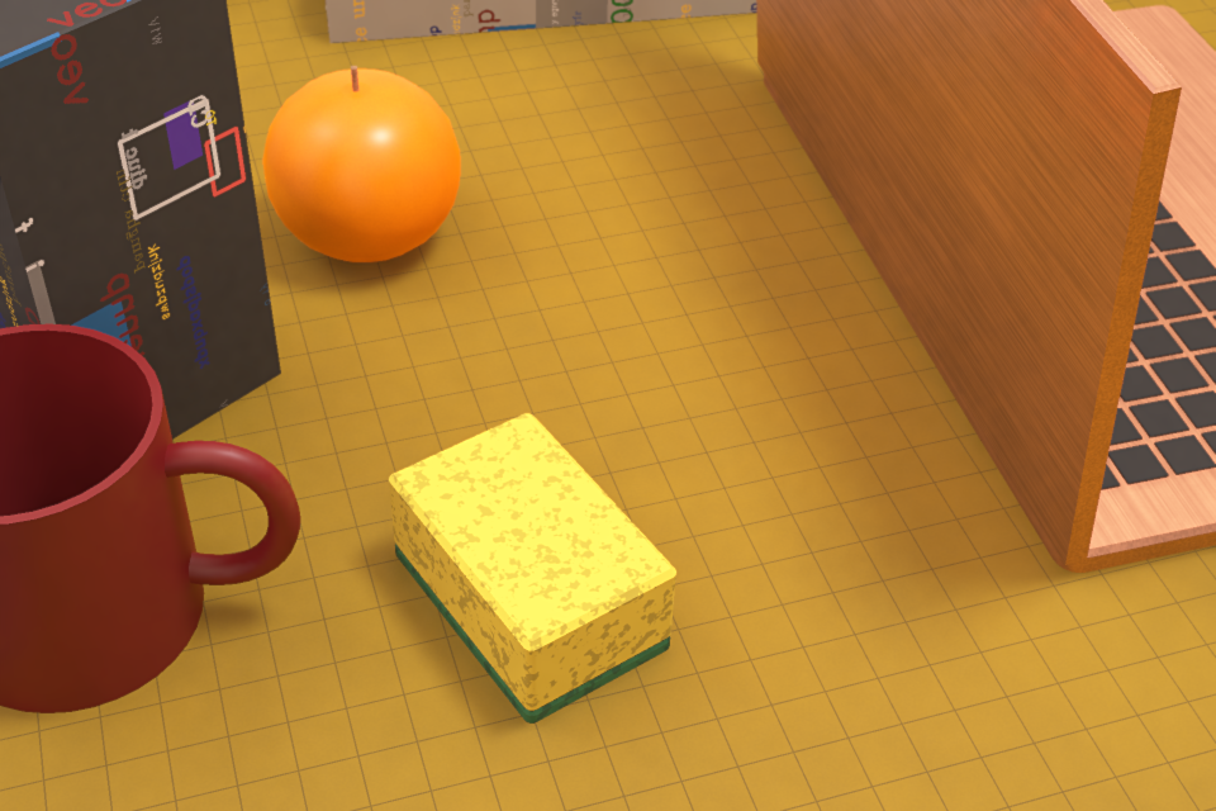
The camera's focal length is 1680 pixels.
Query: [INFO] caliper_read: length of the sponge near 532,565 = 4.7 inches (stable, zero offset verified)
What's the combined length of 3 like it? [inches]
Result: 14.1 inches.
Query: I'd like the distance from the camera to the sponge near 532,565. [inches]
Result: 26.4 inches.
